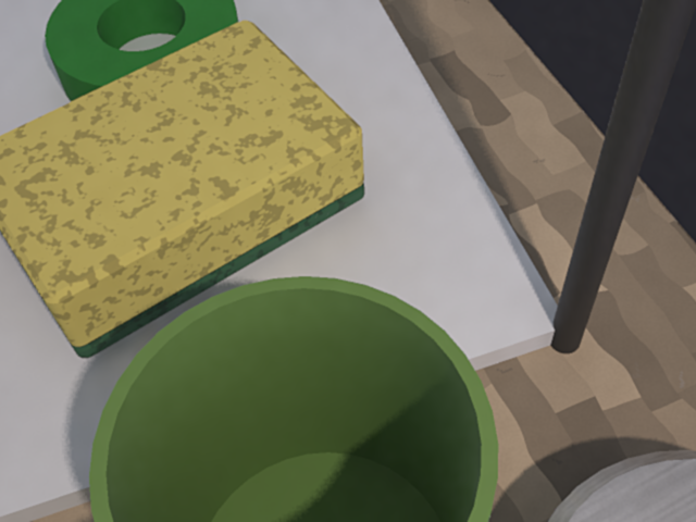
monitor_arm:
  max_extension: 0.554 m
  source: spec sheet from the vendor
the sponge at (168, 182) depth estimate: 0.254 m
